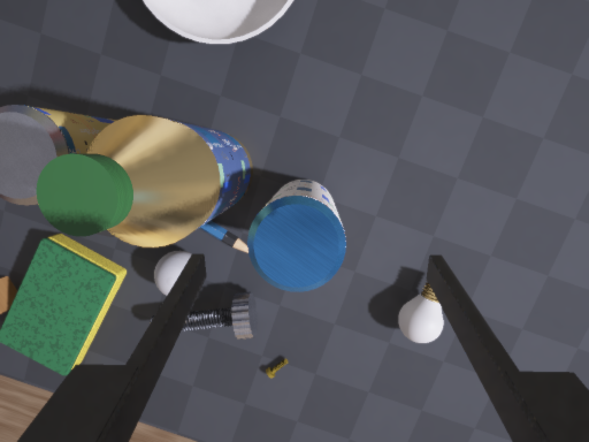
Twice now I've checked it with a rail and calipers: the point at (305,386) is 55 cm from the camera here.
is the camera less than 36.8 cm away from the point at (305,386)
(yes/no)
no
